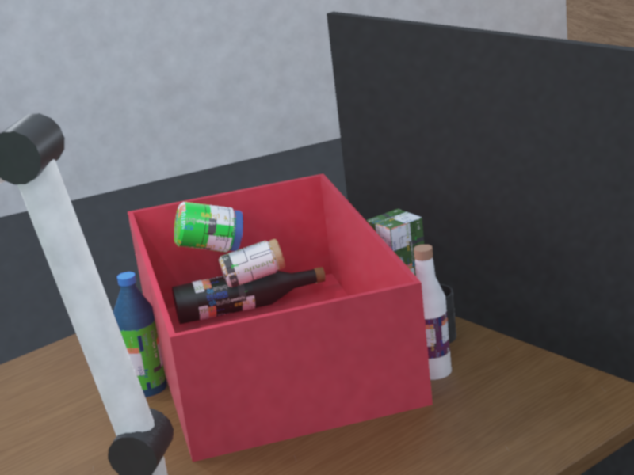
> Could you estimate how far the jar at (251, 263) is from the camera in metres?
The jar at (251, 263) sits 2.25 m from the camera.
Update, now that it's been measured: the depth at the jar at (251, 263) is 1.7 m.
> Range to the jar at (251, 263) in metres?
The jar at (251, 263) is at a depth of 1.7 m.
